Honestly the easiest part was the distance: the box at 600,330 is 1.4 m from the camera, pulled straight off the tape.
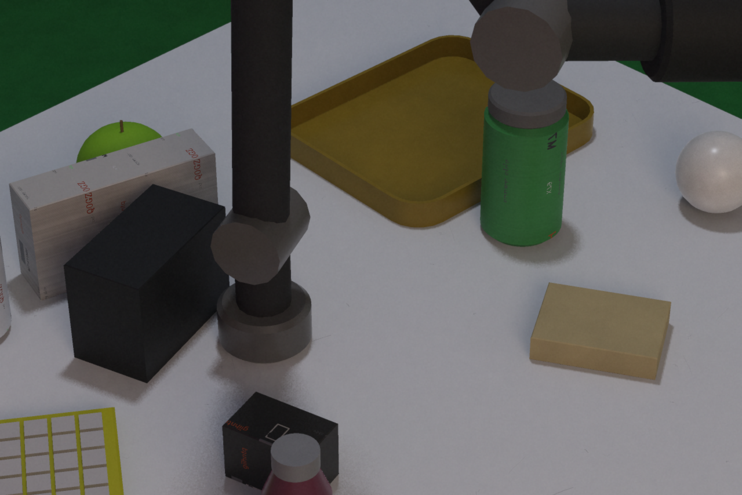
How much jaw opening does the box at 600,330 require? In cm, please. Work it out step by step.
Distance from the camera ≈ 140.0 cm, as given
Edge pixels: (537, 319), (664, 341)
Size in pixels = sqrt((664 - 537)^2 + (341 - 319)^2) = 129 px
Focal length ≈ 1960 px
Actual size = distance from the camera * size in pixels / focal length = 140.0 * 129 / 1960 = 9.2 cm
